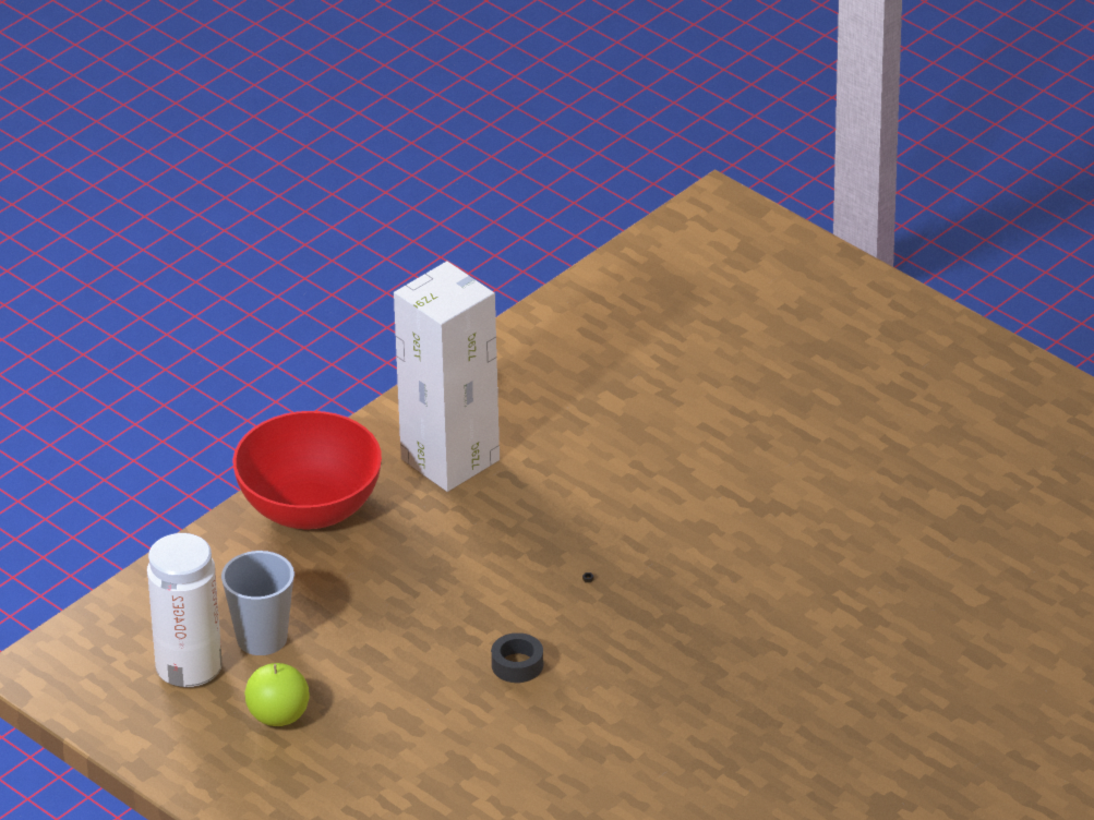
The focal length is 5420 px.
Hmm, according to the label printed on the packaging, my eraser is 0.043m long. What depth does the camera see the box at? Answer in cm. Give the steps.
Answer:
Real span ≈ 22.8 cm
Edge pixels: (443, 264), (452, 487)
Span in the image = √((452 − 443)² + (487 − 264)²) = 223 px
Depth = focal length × real span / span in the image = 5420 × 22.8 / 223 = 554.2 cm
